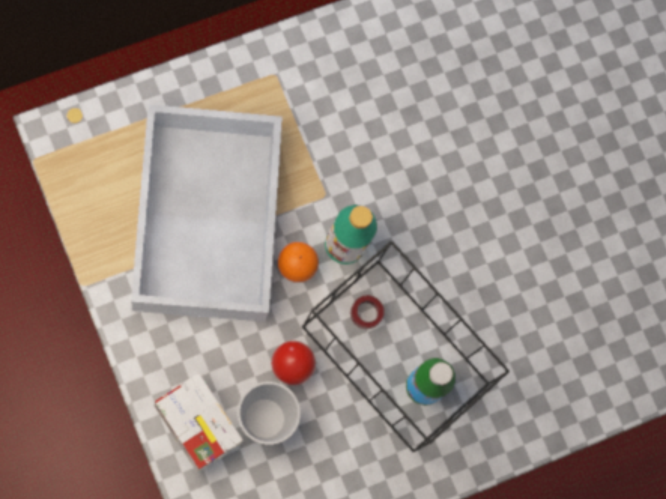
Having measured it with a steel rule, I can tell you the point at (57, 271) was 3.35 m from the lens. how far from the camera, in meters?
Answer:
3.35
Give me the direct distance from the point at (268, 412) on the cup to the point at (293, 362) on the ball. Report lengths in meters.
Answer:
0.11
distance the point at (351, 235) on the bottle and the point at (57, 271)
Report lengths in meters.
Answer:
1.09
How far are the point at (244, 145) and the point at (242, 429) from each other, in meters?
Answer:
0.51
